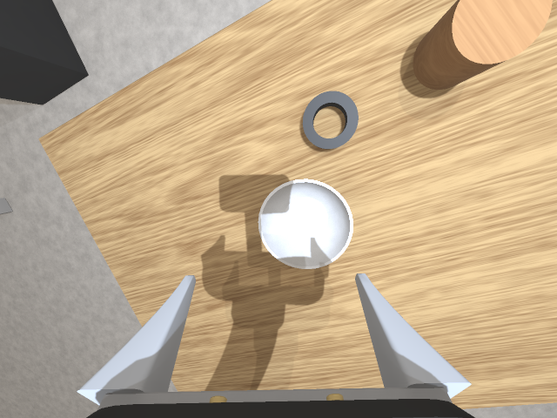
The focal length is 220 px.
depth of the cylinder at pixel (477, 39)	5.6 inches
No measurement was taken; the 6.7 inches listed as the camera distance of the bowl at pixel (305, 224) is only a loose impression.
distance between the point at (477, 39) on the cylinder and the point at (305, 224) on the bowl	7.7 inches
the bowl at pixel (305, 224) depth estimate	10.1 inches
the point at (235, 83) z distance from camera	9.3 inches
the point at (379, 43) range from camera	8.1 inches
